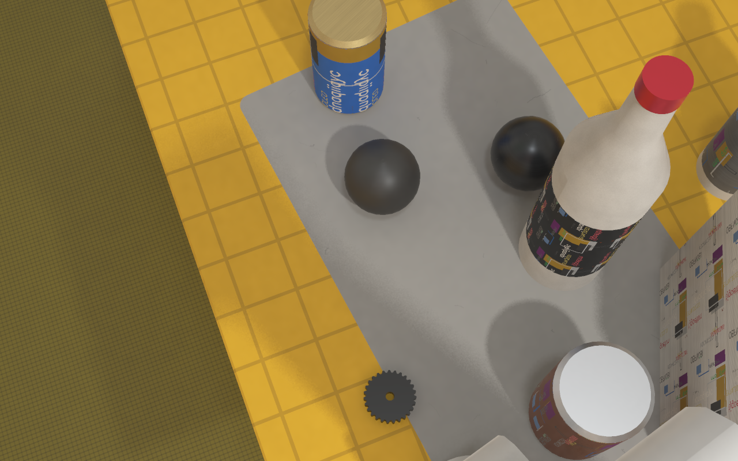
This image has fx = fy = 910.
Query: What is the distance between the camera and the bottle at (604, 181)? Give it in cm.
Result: approximately 60.9 cm
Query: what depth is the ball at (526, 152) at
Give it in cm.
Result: approximately 77.5 cm
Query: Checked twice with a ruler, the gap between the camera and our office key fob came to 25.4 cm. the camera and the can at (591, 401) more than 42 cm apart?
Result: yes
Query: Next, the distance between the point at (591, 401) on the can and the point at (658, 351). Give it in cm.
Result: approximately 15.4 cm
